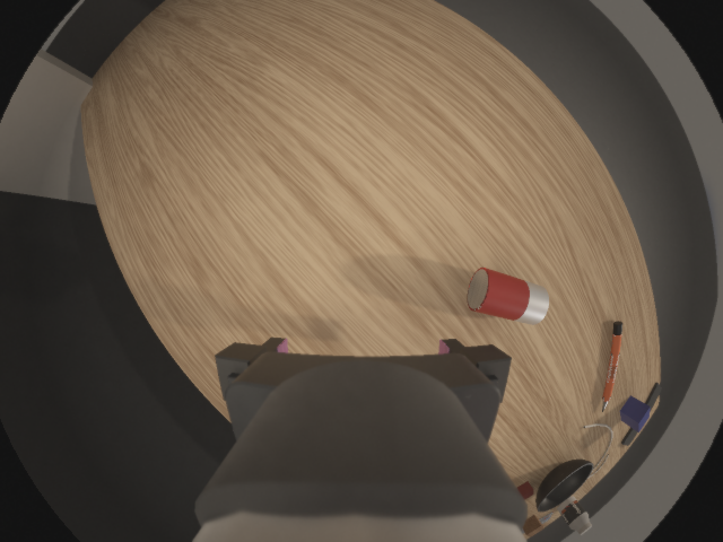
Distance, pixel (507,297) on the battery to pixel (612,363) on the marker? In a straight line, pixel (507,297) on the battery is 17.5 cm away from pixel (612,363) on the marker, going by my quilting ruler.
17.5 cm

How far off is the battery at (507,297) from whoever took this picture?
roughly 10.7 cm

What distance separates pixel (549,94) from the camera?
roughly 12.1 cm

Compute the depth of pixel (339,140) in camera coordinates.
roughly 12.8 cm

